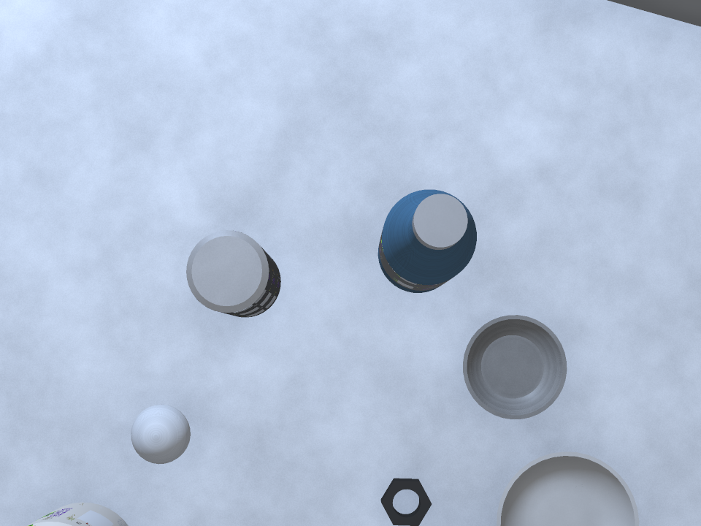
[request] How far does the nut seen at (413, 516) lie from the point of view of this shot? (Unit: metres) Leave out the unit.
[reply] 0.849
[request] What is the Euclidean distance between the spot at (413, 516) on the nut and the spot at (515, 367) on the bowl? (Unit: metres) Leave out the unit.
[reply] 0.133
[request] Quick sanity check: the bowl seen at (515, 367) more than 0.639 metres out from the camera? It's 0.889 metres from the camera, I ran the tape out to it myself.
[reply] yes
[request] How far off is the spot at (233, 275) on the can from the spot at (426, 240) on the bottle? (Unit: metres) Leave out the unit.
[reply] 0.156
